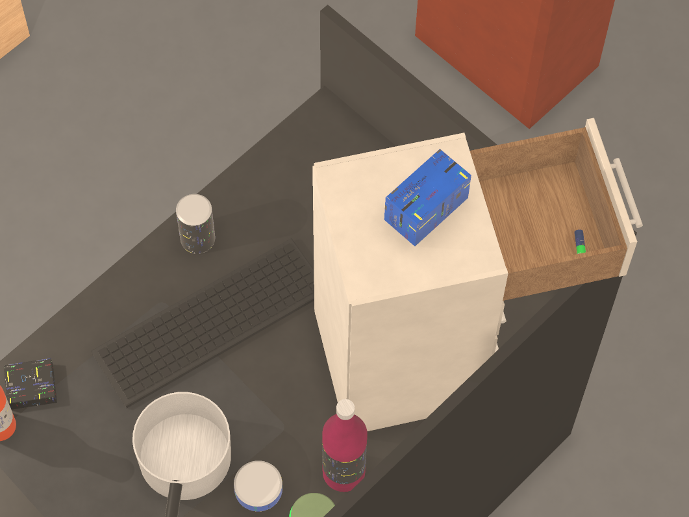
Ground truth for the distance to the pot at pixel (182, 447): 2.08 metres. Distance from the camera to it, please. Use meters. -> 2.08
